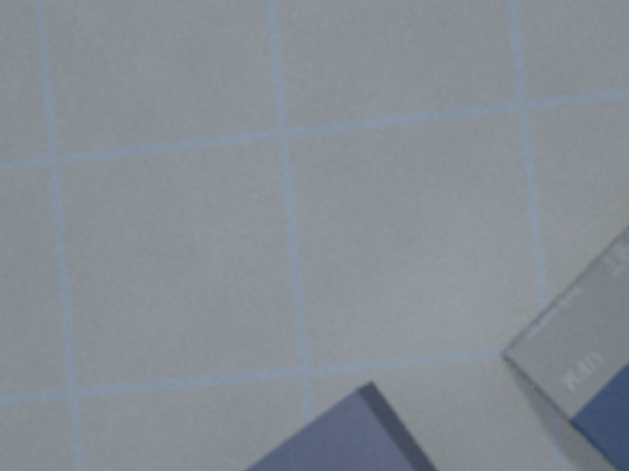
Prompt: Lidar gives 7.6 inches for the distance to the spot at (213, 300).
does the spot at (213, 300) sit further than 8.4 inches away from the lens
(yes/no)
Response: no

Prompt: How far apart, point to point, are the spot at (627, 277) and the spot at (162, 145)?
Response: It comes to 3.7 inches.

